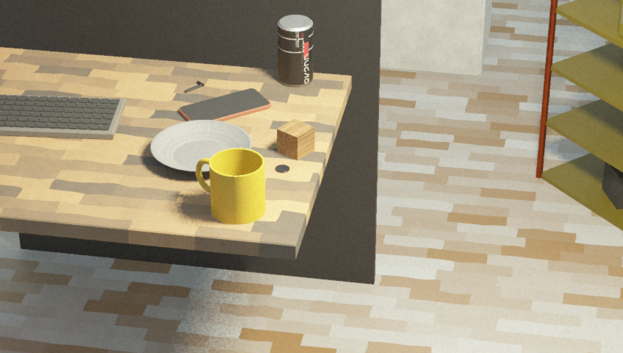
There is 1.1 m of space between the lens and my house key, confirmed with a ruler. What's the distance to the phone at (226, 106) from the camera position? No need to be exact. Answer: It's about 2.9 m away.
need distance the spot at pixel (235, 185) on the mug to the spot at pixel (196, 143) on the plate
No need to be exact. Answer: Just about 0.3 m.
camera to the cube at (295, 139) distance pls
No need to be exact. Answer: Roughly 2.7 m from the viewpoint.
